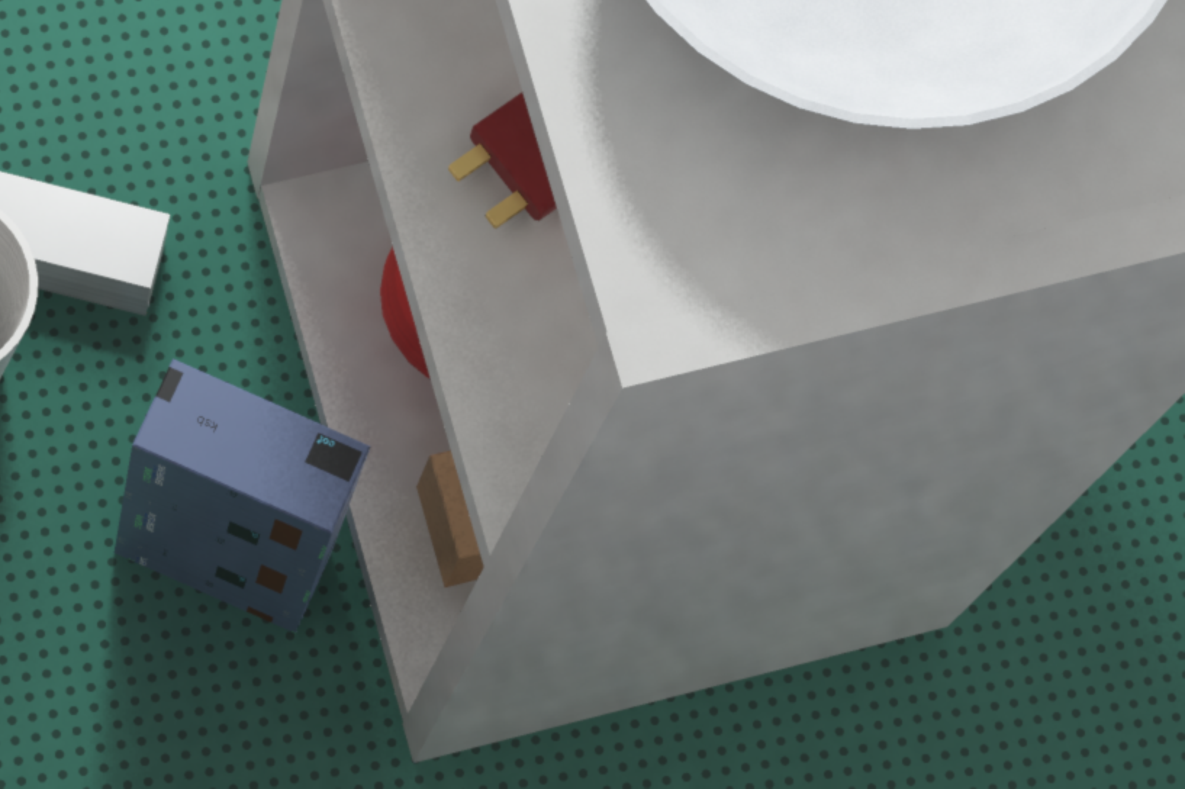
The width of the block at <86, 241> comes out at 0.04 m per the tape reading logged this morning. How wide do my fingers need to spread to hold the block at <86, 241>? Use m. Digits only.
0.04
